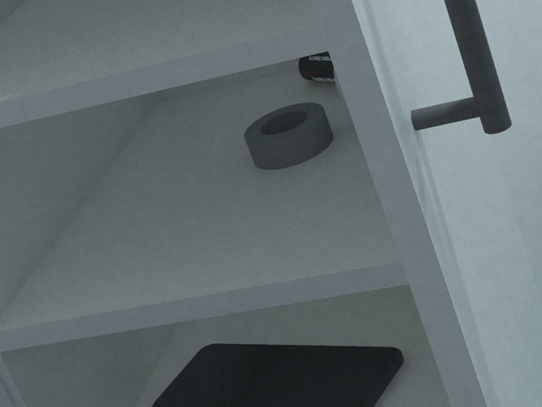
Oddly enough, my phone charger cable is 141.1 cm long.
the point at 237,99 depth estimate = 101 cm
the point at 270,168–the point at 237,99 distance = 14.8 cm
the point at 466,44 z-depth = 50.8 cm
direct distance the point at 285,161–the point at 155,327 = 19.3 cm
